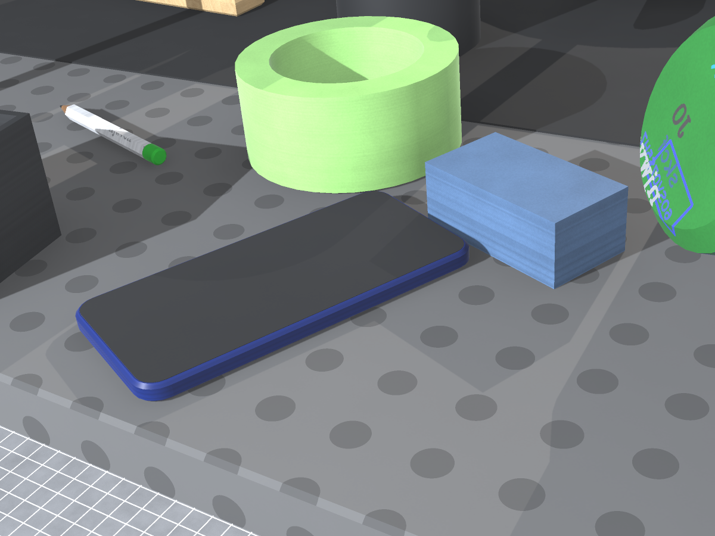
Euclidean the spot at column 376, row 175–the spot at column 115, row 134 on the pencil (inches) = 6.1
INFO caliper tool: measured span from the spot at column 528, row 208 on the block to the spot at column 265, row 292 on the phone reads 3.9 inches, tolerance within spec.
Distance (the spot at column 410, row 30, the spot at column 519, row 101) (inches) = 2.7
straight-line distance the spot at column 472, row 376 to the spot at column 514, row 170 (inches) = 3.9
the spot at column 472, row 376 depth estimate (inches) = 13.7
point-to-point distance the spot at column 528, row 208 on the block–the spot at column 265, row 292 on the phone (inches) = 3.9
